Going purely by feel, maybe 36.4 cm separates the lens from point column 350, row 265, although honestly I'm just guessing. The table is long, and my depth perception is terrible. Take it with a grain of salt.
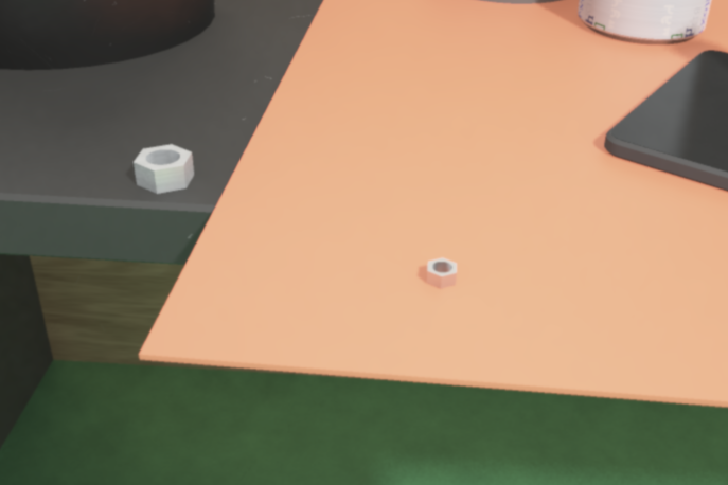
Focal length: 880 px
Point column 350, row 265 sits 29.9 cm from the camera.
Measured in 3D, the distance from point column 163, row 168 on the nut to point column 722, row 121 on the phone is 24 cm.
